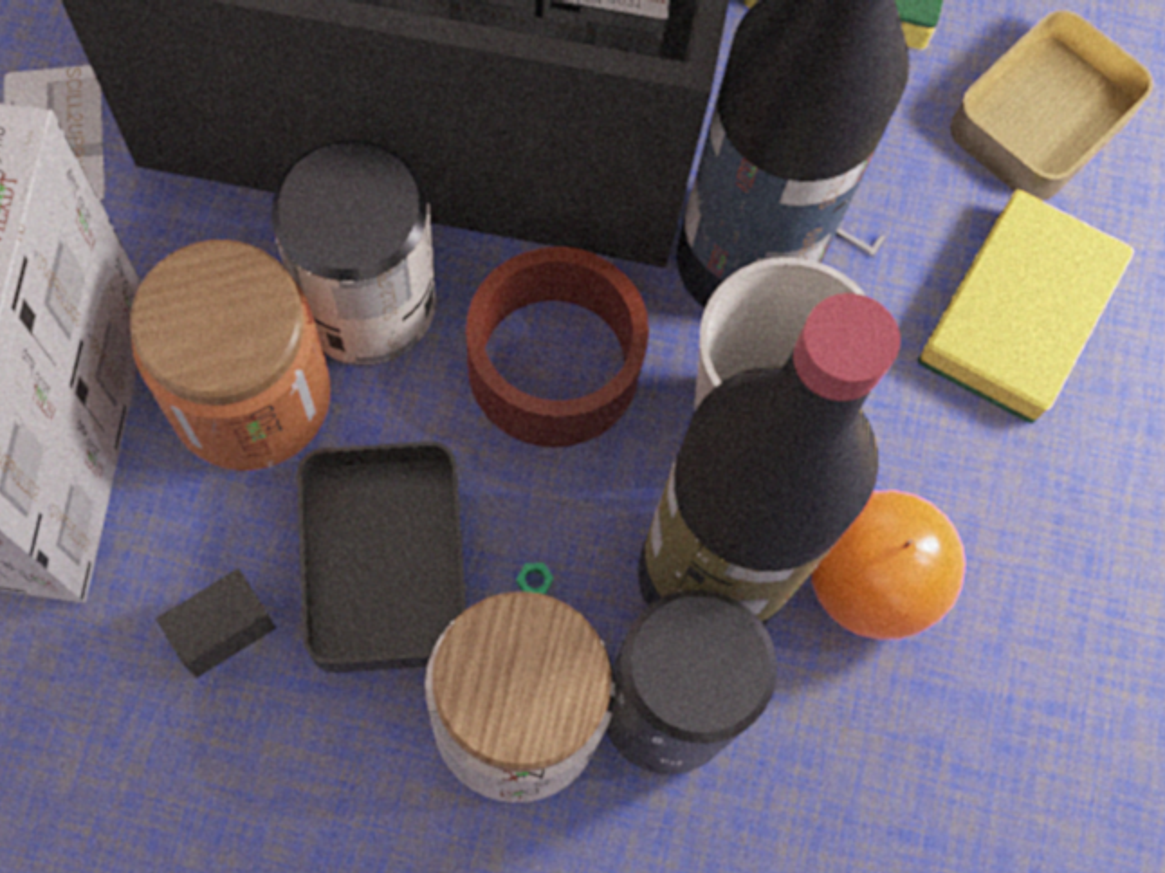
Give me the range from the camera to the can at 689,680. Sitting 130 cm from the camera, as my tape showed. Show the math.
Depth ≈ 130.0 cm, as given
There's nothing to calculate: the depth is 130.0 cm.
